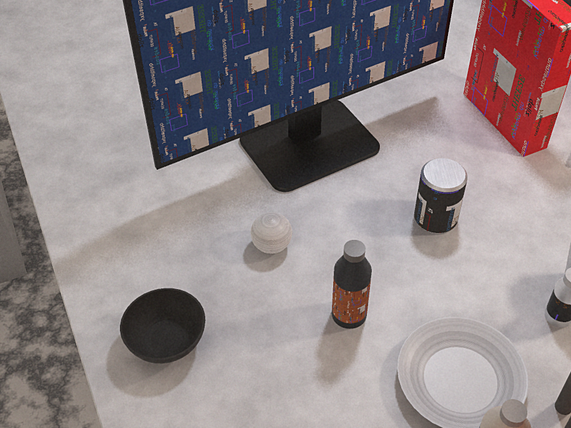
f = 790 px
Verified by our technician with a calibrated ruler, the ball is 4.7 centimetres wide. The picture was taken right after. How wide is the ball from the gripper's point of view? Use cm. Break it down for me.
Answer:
Physical span = 4.7 cm (as stated)
Answer: 4.7 cm
